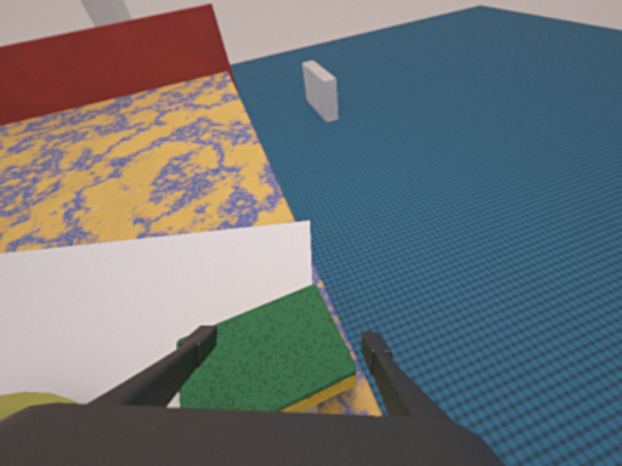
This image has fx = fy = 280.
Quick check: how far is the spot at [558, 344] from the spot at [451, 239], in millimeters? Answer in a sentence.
Taking depth into account, the spot at [558, 344] and the spot at [451, 239] are 573 mm apart.
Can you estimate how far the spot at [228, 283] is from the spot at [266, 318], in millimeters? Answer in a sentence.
The straight-line distance between the spot at [266, 318] and the spot at [228, 283] is 79 mm.
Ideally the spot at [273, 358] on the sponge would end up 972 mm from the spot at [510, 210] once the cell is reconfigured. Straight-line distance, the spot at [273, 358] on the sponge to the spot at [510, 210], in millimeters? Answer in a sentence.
The Euclidean distance from the spot at [273, 358] on the sponge to the spot at [510, 210] measures 1725 mm.
